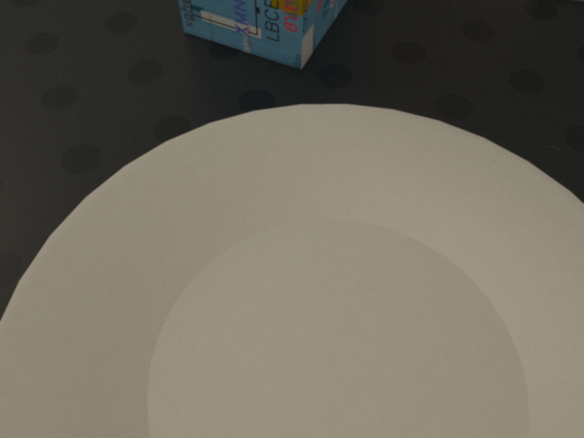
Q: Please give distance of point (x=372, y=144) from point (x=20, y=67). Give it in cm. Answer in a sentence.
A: The direct distance between point (x=372, y=144) and point (x=20, y=67) works out to 17.7 centimetres.
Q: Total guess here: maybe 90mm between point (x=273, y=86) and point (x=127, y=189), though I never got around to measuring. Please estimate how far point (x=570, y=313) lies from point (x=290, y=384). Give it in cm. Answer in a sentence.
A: Point (x=570, y=313) and point (x=290, y=384) are 9.9 centimetres apart.
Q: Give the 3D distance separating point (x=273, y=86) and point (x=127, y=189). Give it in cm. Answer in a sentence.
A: The Euclidean distance from point (x=273, y=86) to point (x=127, y=189) measures 9.4 centimetres.
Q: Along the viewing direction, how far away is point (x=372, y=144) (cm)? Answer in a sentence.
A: Along the camera's viewing axis, point (x=372, y=144) is 24 centimetres out.
